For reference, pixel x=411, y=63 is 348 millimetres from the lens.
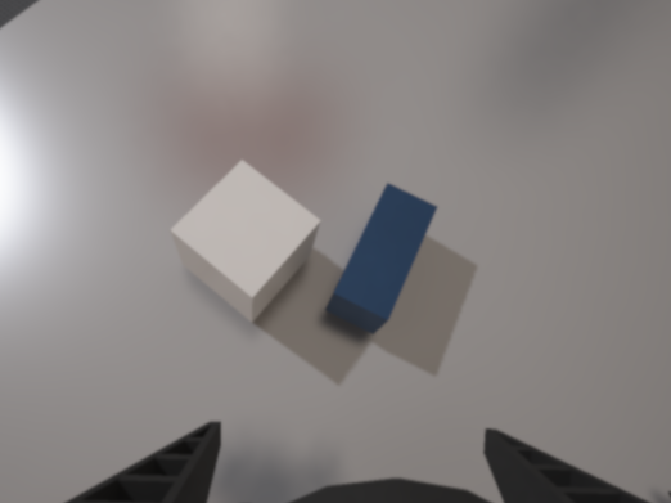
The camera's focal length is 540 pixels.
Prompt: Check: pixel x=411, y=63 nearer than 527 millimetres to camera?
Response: Yes.

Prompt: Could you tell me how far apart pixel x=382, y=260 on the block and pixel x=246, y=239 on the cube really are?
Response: 67 millimetres.

